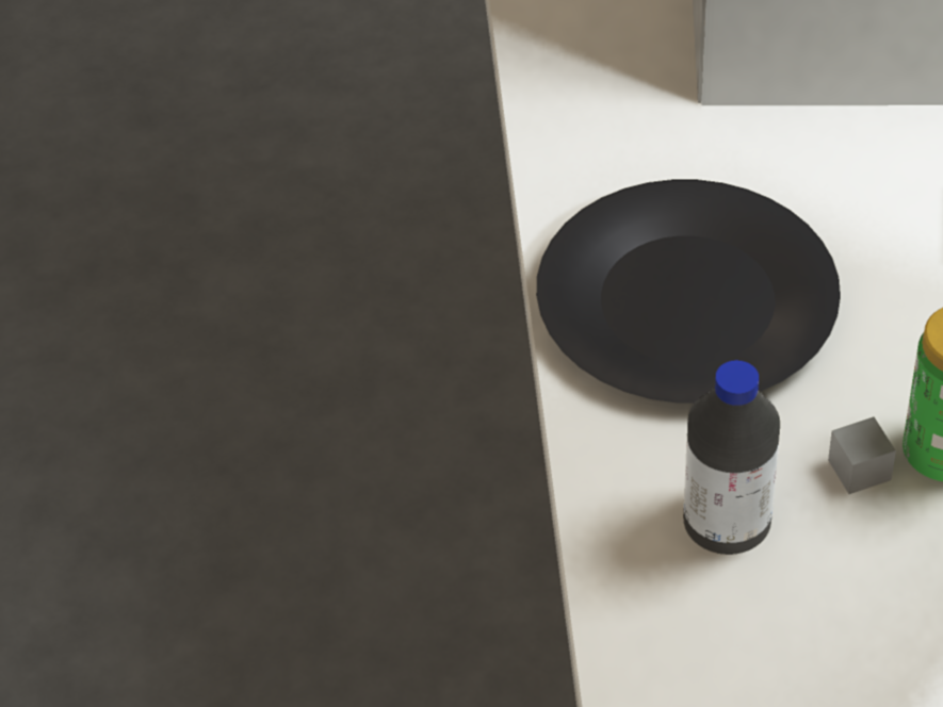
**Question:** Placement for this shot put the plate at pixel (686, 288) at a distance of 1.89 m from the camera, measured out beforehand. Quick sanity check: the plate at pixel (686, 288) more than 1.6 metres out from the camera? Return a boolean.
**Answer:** true

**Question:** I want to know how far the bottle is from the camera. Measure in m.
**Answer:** approx. 1.64 metres

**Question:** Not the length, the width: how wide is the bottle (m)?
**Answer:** approx. 0.06 metres

